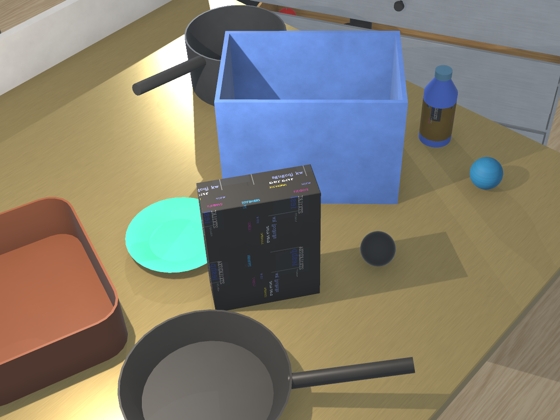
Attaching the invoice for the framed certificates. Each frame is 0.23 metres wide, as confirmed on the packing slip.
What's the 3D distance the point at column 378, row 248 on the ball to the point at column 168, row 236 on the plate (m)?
0.354 m

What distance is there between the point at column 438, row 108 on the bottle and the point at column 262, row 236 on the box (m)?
0.476 m

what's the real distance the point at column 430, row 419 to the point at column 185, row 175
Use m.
0.627 m

